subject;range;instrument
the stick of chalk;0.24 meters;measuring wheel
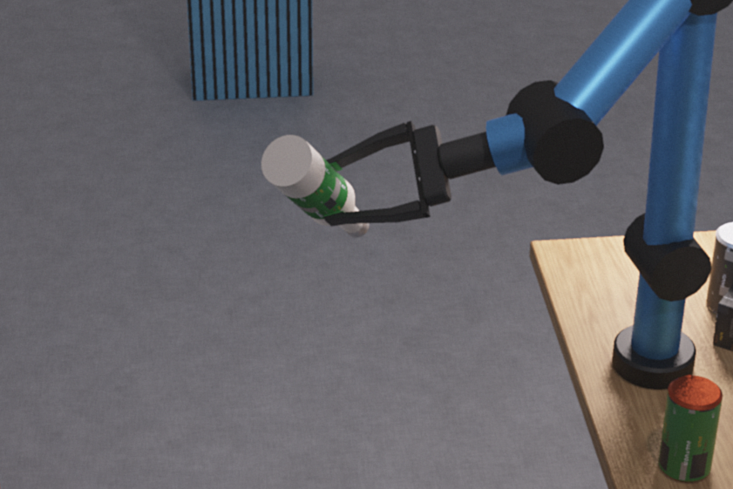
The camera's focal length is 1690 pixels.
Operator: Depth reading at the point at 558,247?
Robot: 2.5 meters.
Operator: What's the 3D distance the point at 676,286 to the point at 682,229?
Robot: 0.08 meters.
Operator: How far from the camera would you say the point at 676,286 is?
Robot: 2.14 meters.
